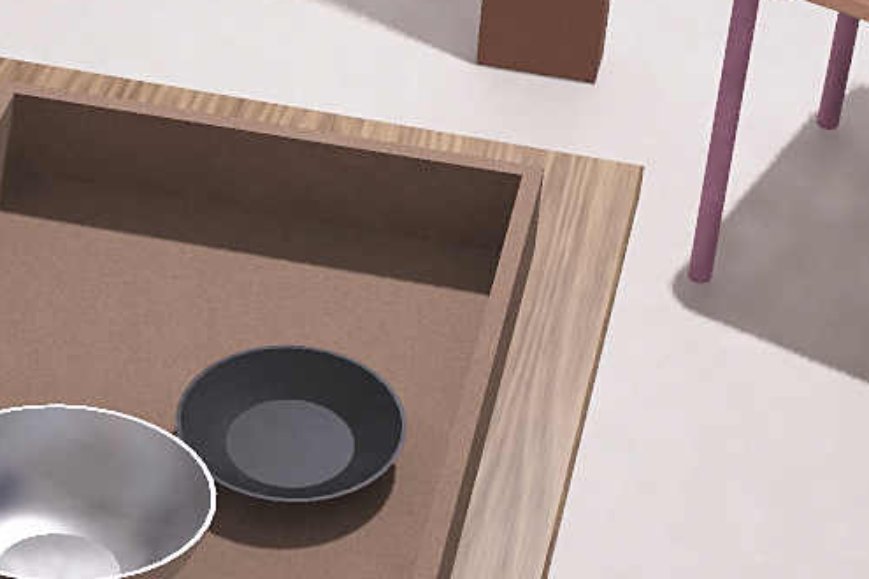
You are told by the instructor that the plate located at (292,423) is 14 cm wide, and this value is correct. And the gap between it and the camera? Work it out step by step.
Actual size ~ 14.0 cm (from the question)
Endpoints: (176, 423), (406, 423)
Size in pixels = 406 - 176 = 230 px
Focal length ~ 2580 px
Distance from the camera = focal length * actual size / size in pixels = 2580 * 14.0 / 230 = 157.0 cm
